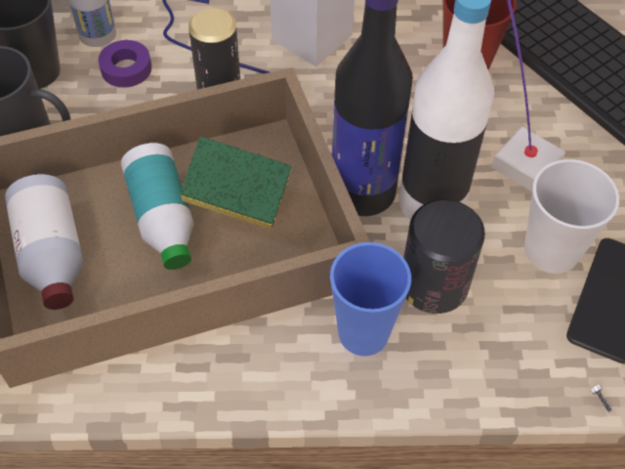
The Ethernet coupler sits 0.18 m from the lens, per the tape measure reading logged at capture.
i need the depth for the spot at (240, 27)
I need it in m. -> 1.189 m.
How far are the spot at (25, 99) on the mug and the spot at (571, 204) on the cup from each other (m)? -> 0.603 m.
